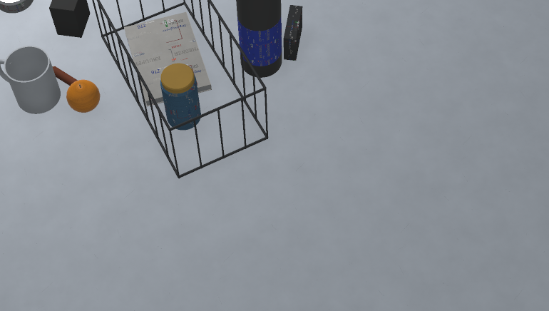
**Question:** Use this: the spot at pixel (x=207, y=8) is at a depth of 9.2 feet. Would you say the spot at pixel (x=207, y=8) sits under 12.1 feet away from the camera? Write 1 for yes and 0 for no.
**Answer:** 1

